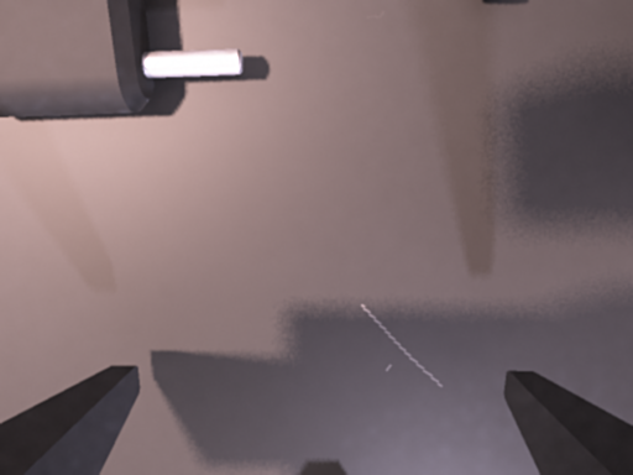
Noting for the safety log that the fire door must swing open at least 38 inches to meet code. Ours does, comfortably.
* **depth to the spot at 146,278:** 4.2 inches.
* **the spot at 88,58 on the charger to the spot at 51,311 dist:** 2.3 inches.
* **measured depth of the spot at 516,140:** 3.9 inches.
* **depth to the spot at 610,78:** 3.8 inches.
